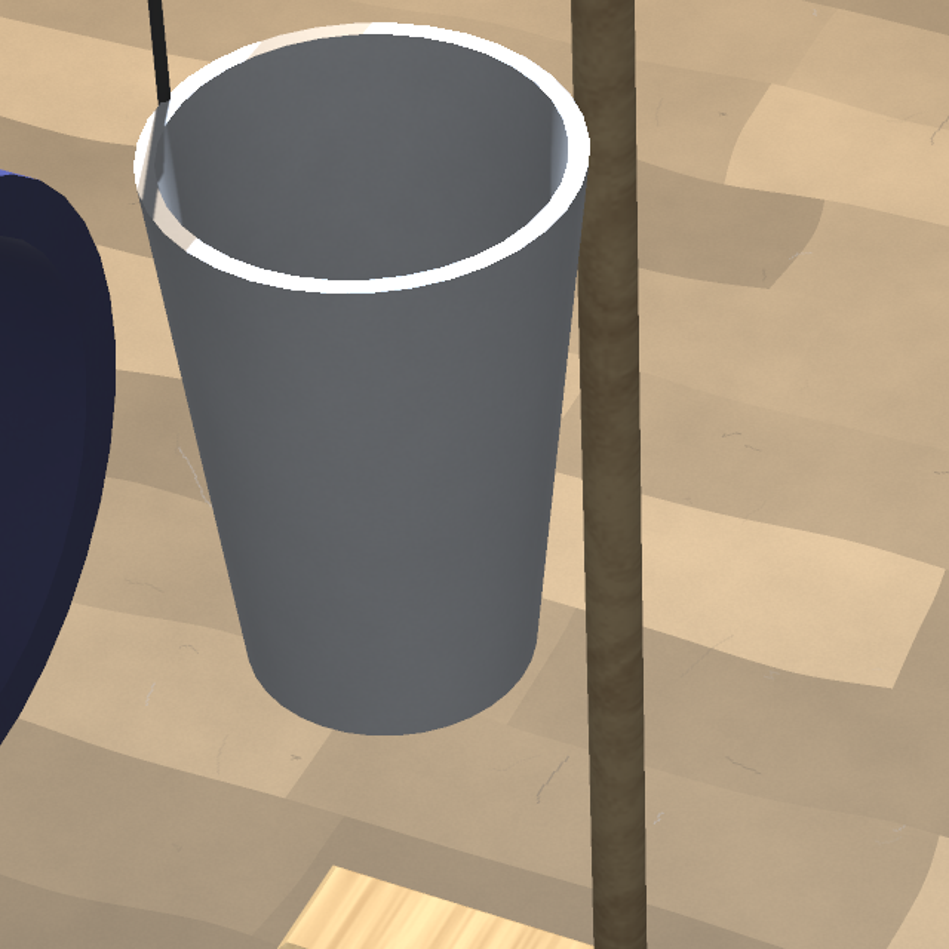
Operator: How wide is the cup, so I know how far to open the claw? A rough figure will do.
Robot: roughly 0.06 m
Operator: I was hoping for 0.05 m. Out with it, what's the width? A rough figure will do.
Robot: Somewhere near 0.06 m.
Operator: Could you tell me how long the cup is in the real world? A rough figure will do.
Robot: Approximately 0.11 m.
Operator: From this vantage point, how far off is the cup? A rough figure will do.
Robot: I'd estimate 0.63 m.
